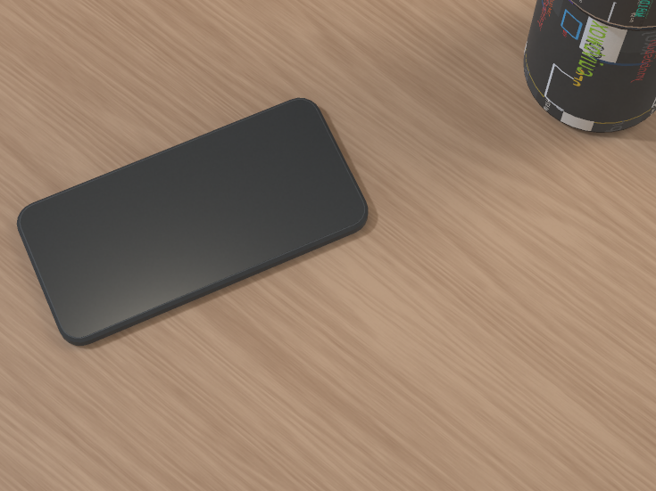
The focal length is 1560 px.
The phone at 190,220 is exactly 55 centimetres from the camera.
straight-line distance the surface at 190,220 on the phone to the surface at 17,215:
6.3 centimetres
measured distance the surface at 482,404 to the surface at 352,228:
7.7 centimetres
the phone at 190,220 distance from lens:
55 centimetres
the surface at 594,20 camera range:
49.9 centimetres
